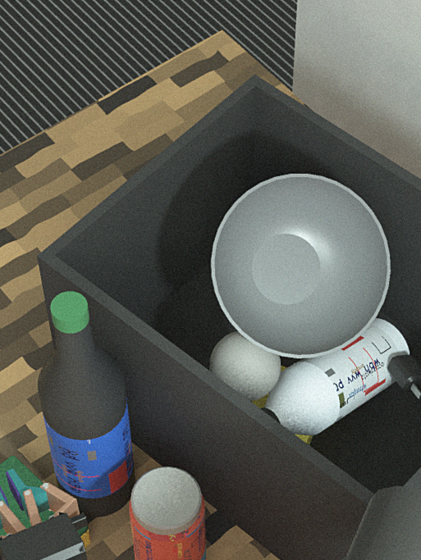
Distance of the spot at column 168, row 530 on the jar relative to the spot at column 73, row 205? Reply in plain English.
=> Around 50 cm, point to point.
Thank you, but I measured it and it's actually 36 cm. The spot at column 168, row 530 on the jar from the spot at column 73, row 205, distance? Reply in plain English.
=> The stated value is 36 cm.
